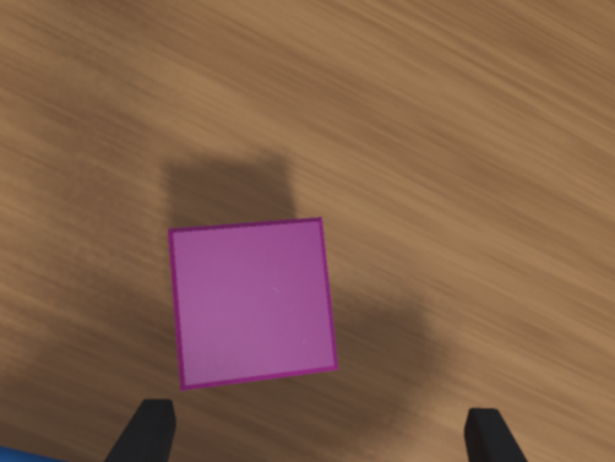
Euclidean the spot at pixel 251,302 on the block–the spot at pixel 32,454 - 6.5 centimetres
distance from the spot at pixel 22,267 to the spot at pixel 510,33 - 15.5 centimetres
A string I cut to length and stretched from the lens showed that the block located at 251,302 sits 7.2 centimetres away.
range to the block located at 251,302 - 7.2 centimetres
